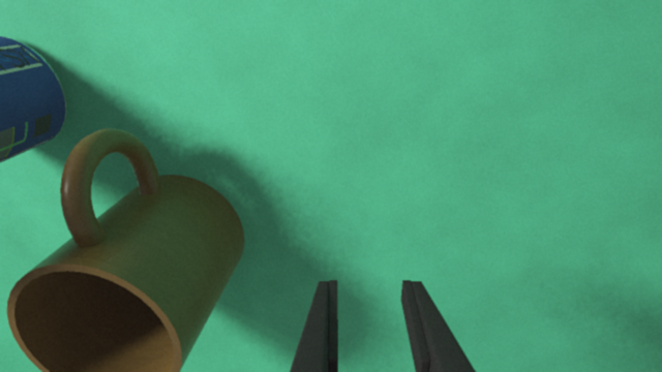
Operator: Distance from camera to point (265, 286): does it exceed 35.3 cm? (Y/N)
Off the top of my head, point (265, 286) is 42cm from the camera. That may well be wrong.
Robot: N
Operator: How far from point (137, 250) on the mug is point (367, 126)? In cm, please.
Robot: roughly 11.1 cm
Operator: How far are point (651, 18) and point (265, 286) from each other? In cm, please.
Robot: roughly 21.9 cm
